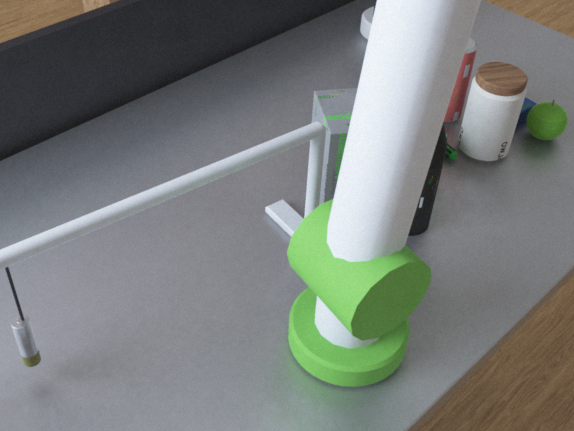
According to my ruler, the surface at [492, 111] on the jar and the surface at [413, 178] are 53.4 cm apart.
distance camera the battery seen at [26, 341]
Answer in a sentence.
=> The depth is 90.5 cm.
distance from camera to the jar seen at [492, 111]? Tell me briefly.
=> 127.1 cm from the camera.
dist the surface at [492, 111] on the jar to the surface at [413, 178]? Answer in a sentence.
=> No need to estimate: it's 53.4 cm.
